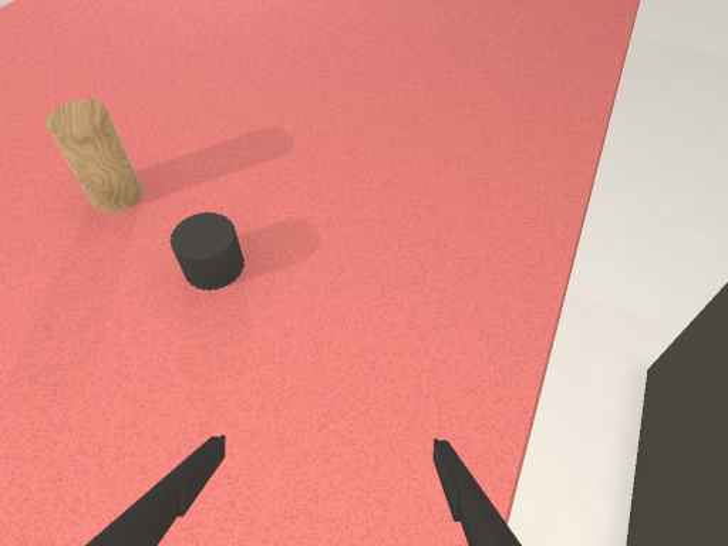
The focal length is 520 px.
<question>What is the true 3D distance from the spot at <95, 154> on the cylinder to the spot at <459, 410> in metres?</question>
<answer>0.276 m.</answer>
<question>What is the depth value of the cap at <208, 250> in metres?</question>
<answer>0.309 m.</answer>
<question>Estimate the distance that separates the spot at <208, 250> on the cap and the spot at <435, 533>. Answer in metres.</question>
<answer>0.197 m.</answer>
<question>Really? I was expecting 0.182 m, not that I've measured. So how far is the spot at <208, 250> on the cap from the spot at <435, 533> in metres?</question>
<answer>0.197 m.</answer>
